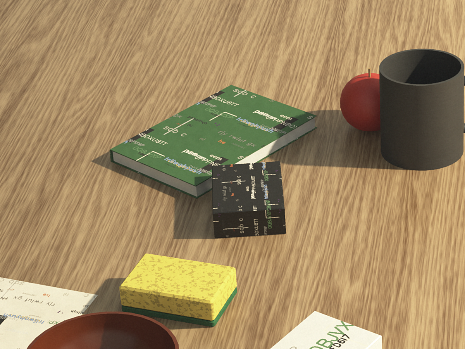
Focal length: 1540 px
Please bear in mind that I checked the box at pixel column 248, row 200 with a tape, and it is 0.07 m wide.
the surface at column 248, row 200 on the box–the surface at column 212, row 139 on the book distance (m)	0.16
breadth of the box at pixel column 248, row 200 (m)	0.07
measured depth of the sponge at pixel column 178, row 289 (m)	1.39
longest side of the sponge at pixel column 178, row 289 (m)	0.1
